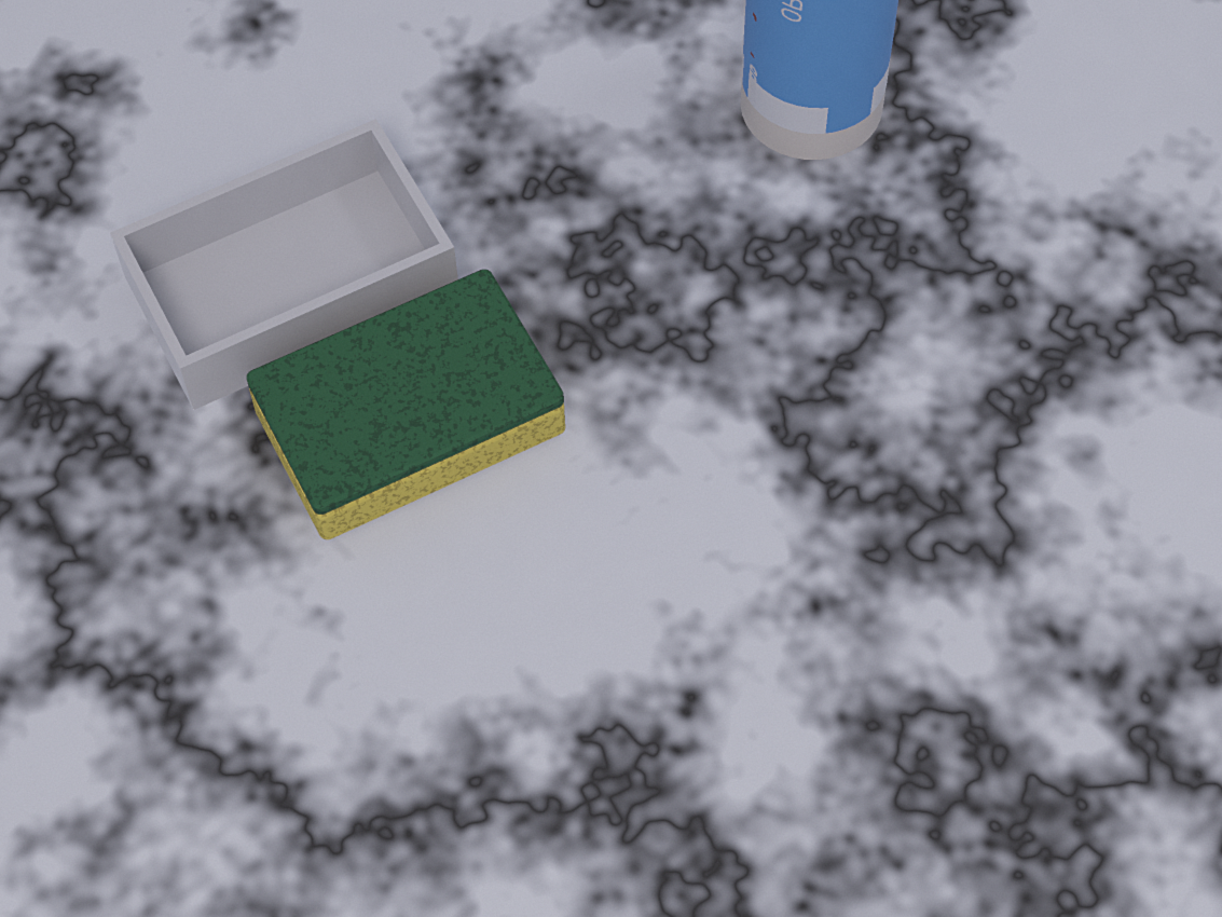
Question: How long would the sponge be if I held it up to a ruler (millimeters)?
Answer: It measures roughly 90 mm.

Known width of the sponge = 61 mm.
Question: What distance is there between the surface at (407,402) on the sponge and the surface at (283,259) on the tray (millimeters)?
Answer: I get 88 mm.

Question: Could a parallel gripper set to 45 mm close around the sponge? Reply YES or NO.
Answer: NO

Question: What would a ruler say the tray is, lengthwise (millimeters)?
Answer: It's 101 mm long.

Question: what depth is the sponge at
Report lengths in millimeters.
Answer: The camera is 756 mm from the sponge.

